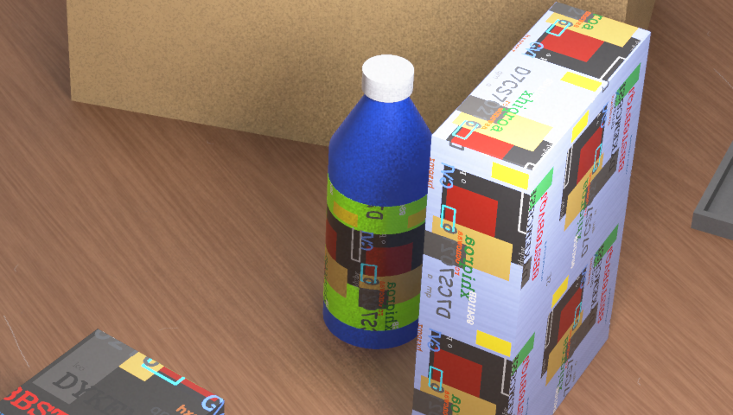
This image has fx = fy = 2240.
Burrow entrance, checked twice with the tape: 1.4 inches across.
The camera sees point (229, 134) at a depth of 61.4 inches.
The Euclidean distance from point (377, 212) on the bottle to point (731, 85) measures 16.3 inches.
